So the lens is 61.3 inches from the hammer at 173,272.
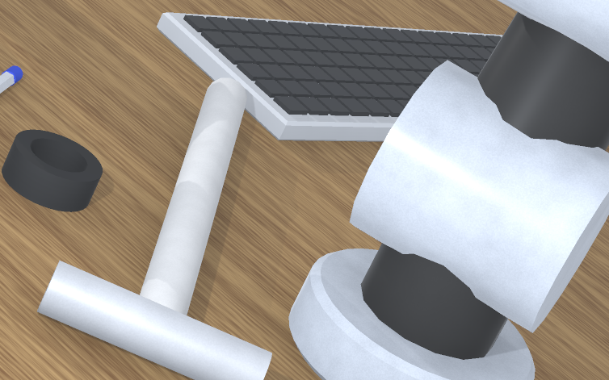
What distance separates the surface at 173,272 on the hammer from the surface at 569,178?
10.7 inches.
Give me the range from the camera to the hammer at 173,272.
61.3 inches.
